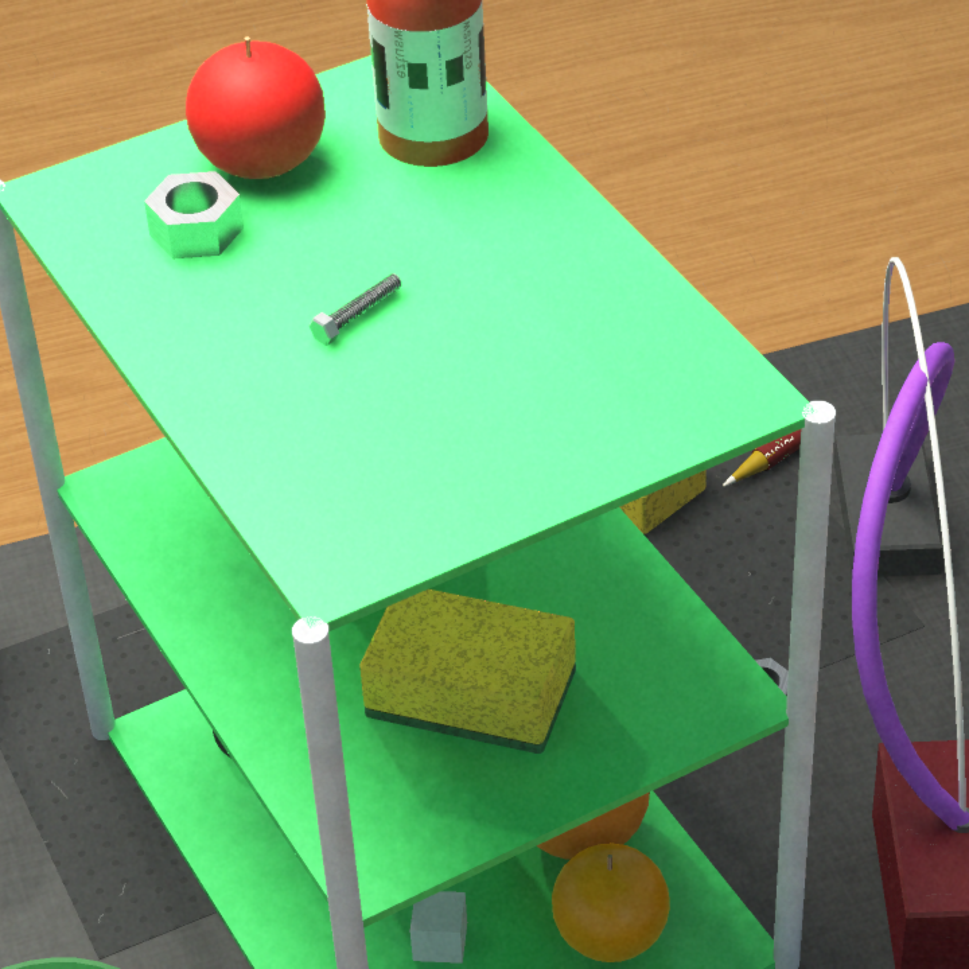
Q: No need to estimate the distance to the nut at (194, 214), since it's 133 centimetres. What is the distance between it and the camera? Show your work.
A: Depth ≈ 133.0 cm (as stated)
No estimate is needed, so the answer is 133.0 cm.
